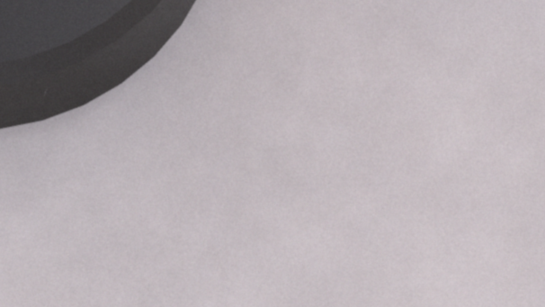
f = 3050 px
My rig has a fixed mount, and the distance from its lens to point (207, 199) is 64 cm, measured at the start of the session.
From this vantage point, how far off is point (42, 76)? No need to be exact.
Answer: 62 cm
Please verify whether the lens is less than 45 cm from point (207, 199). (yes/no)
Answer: No
